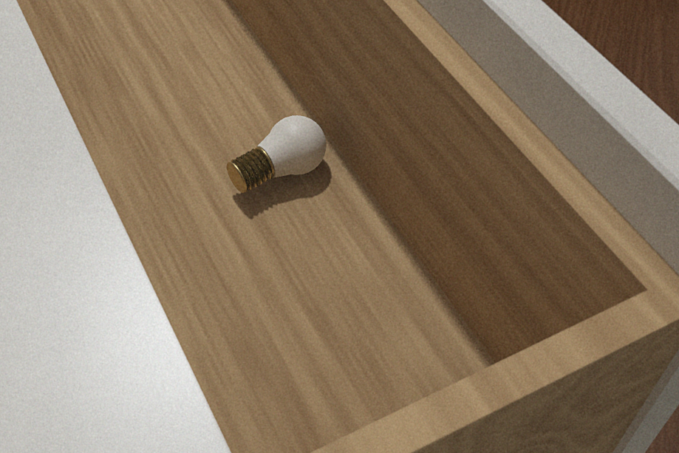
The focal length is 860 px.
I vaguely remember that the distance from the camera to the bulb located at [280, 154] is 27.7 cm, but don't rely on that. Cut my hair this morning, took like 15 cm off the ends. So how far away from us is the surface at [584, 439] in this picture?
20.5 cm
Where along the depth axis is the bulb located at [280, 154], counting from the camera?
28.4 cm
